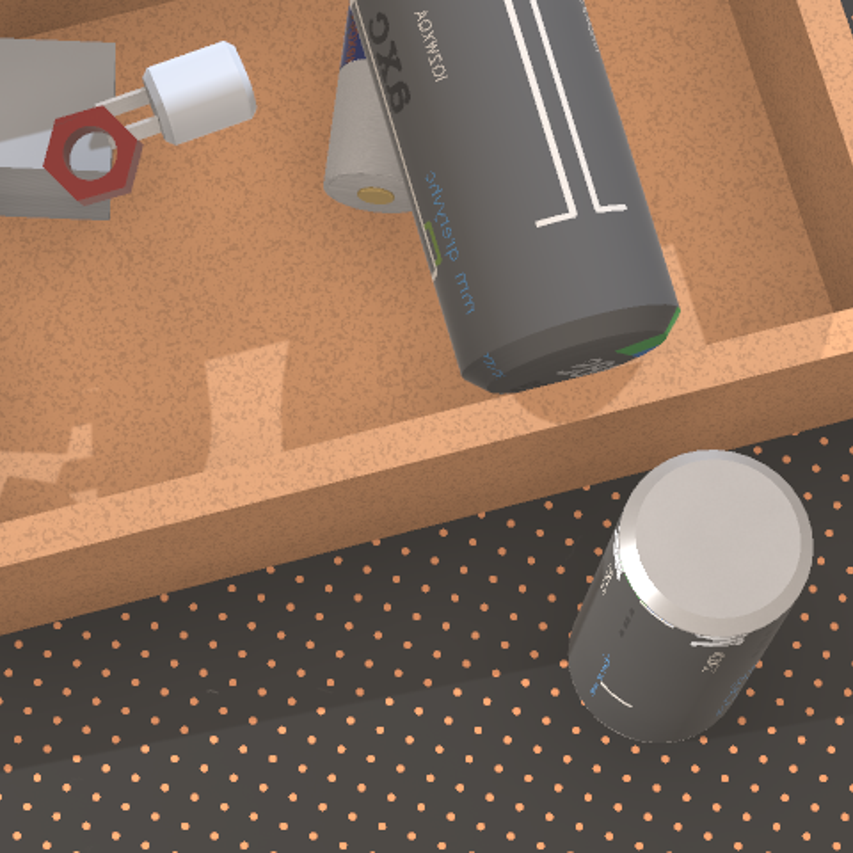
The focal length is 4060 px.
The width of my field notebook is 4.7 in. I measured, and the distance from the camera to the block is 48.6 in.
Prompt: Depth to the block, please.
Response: Relative to the camera, the block sits at a depth of 48.6 in.

